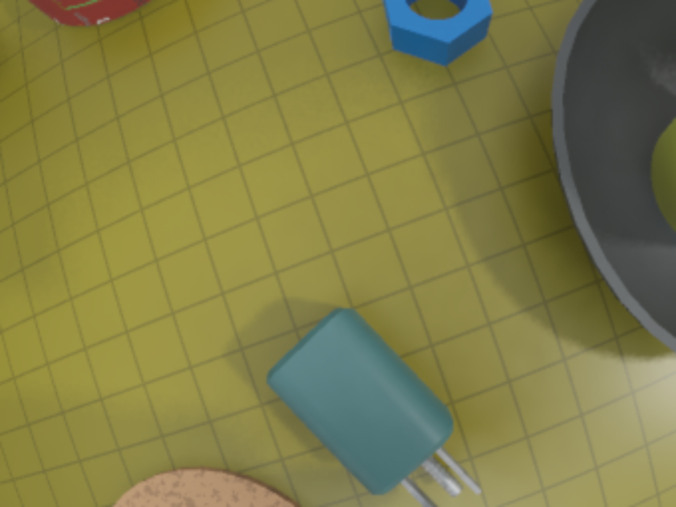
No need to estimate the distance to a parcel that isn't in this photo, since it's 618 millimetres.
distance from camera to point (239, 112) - 177 millimetres
